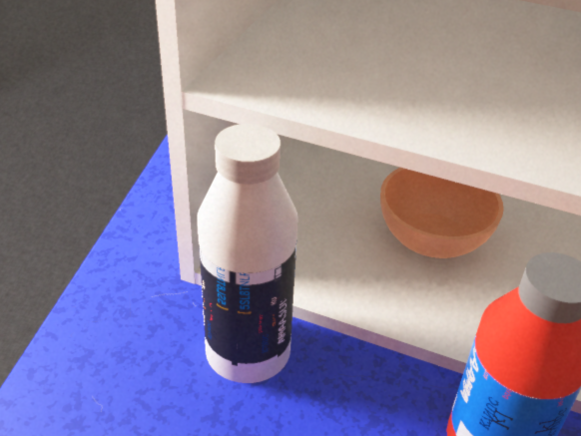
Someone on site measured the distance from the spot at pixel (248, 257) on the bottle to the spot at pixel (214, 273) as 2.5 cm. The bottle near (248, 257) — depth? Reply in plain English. The range from the camera to the bottle near (248, 257) is 34.4 cm.
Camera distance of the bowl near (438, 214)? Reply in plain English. The distance from the camera to the bowl near (438, 214) is 50.6 cm.
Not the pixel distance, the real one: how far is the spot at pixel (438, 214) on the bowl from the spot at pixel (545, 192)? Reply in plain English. The 3D distance between the spot at pixel (438, 214) on the bowl and the spot at pixel (545, 192) comes to 18.2 cm.
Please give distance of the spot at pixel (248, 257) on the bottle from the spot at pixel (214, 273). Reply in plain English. Going straight from the spot at pixel (248, 257) on the bottle to the spot at pixel (214, 273) covers 2.5 cm.
